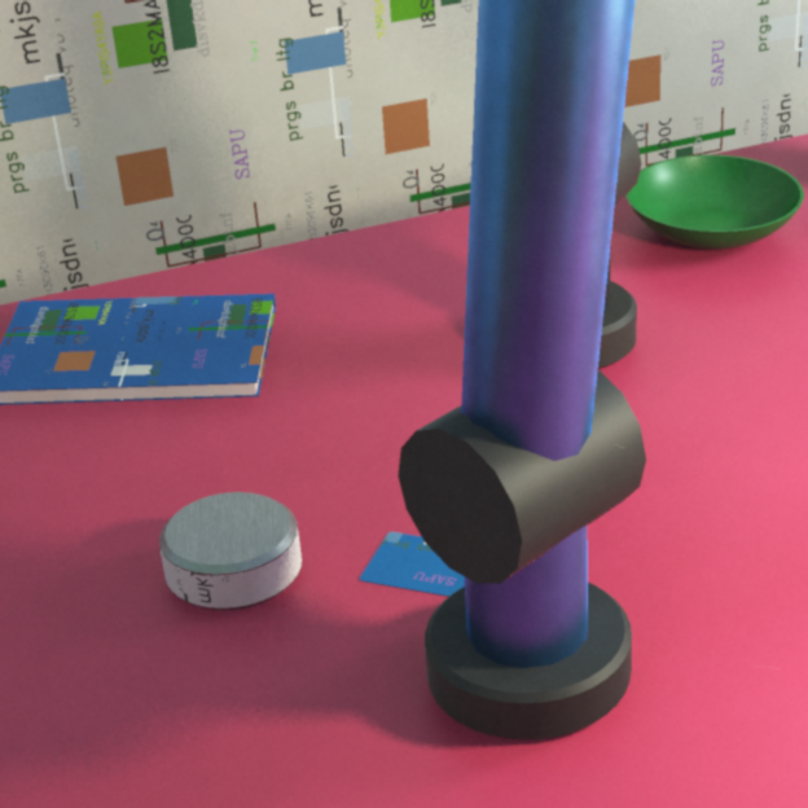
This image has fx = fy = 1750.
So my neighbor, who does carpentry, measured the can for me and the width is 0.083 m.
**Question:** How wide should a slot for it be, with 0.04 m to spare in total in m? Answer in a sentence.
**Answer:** That comes to 0.123 m.

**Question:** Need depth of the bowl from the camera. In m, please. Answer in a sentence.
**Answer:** The distance between the lens and the bowl is 1.56 m.

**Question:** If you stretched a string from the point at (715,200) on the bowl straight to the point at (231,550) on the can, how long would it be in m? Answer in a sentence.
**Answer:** The Euclidean distance from the point at (715,200) on the bowl to the point at (231,550) on the can measures 0.651 m.

